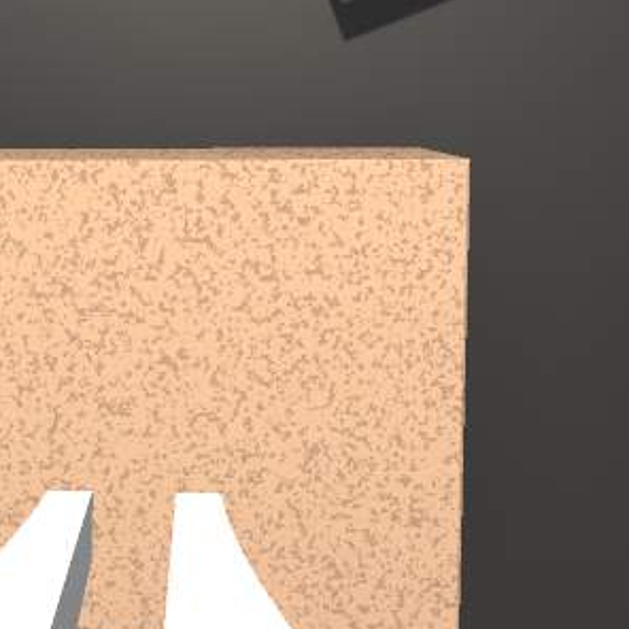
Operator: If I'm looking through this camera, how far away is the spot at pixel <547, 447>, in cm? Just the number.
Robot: 29
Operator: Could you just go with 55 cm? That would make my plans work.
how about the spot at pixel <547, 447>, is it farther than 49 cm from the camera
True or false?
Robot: False.
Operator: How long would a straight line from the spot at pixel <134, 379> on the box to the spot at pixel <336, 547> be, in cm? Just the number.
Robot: 6
